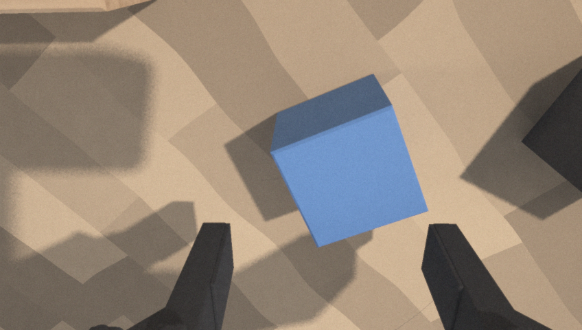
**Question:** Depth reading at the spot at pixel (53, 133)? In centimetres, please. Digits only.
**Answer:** 15.9

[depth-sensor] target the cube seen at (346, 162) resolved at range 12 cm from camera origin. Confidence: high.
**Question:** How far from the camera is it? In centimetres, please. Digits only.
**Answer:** 12

